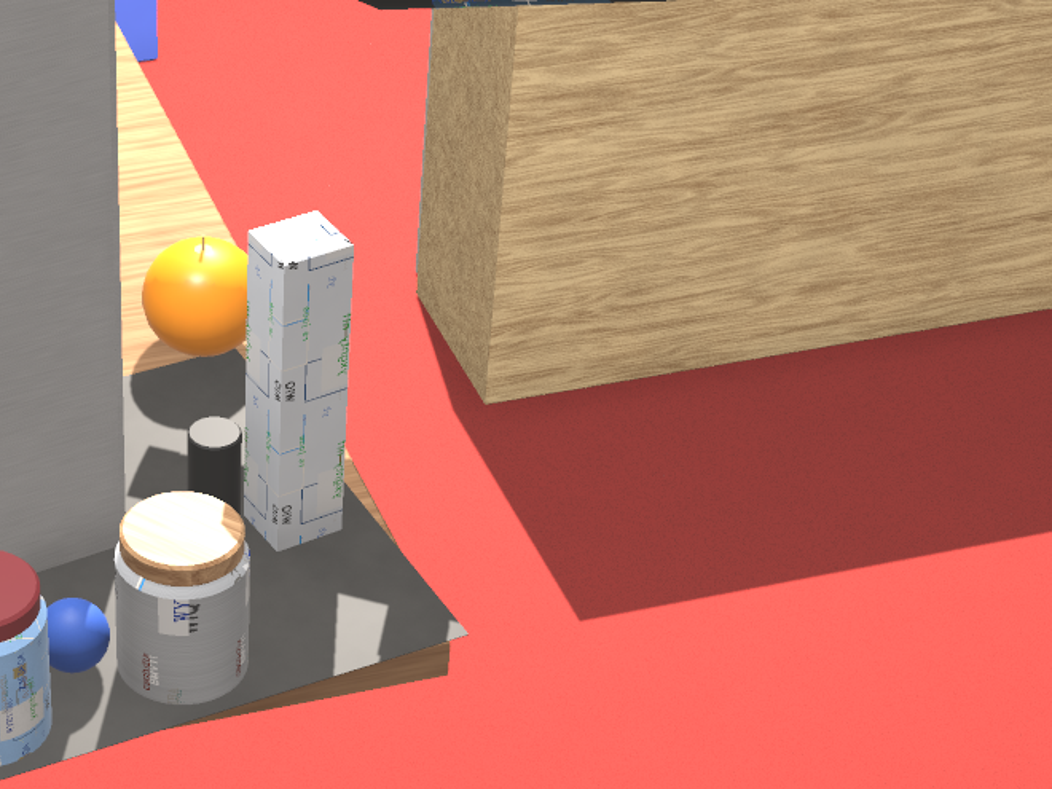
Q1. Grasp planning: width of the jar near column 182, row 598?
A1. About 0.07 metres

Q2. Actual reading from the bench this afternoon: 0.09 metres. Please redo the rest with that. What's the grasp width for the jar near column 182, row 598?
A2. 0.09 metres

